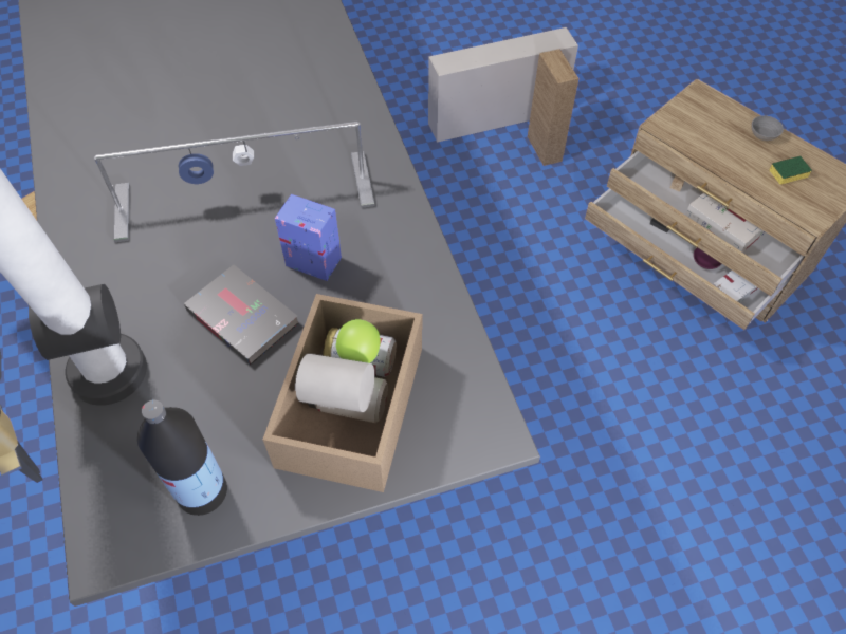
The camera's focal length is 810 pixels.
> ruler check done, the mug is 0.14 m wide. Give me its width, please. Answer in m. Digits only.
0.14
